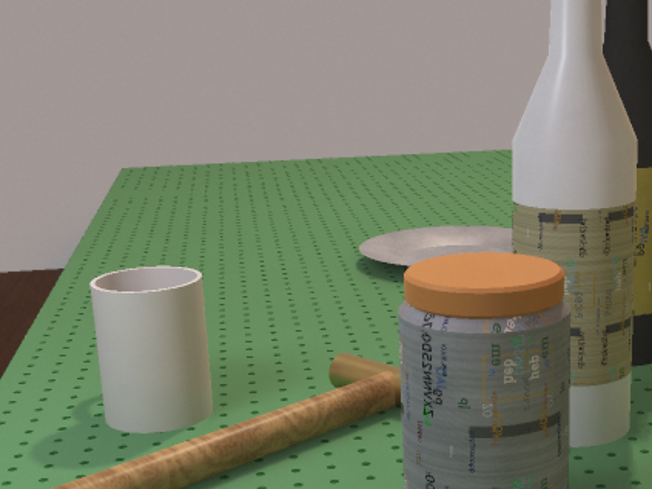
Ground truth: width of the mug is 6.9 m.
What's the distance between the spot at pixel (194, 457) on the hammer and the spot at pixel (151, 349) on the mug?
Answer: Just about 10.8 cm.
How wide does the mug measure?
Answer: 6.9 m can't be right. It looks like about 6.9 cm.
